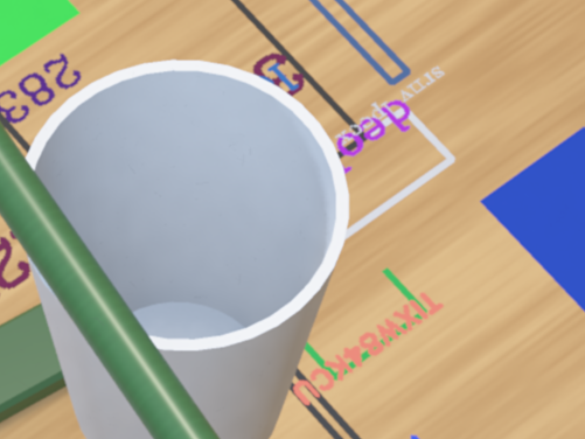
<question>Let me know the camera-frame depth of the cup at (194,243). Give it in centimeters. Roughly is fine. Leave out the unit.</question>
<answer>96</answer>
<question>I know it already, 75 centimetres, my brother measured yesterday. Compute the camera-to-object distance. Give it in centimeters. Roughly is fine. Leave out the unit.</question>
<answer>75</answer>
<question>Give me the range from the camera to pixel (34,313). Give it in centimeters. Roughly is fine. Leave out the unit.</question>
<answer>98</answer>
